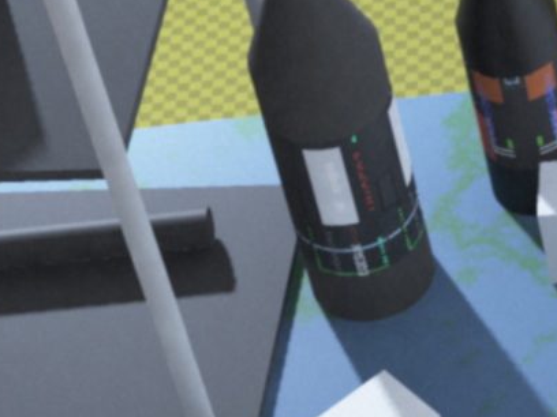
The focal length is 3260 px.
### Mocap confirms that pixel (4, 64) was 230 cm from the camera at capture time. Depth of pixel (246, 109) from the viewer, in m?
It's 4.04 m away.

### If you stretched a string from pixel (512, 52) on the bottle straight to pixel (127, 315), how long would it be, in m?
It comes to 0.39 m.

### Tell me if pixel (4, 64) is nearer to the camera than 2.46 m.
Yes.

